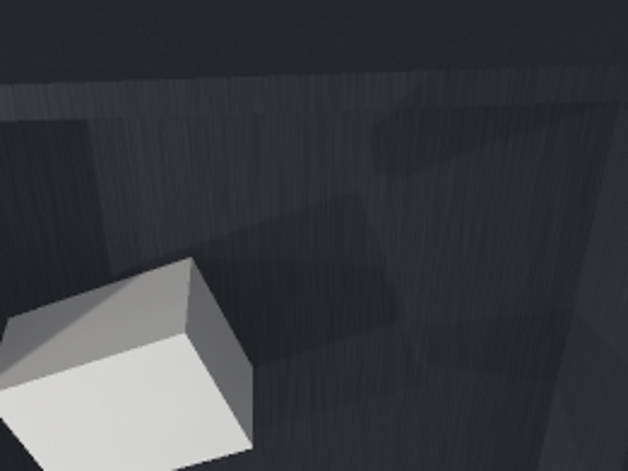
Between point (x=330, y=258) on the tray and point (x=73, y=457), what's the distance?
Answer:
Approx. 65 mm
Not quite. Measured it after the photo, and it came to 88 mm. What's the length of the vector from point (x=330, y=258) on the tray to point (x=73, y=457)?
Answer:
88 mm
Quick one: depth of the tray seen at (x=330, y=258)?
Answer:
Approx. 251 mm
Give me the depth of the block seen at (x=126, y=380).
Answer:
Approx. 231 mm
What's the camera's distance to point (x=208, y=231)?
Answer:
Approx. 244 mm
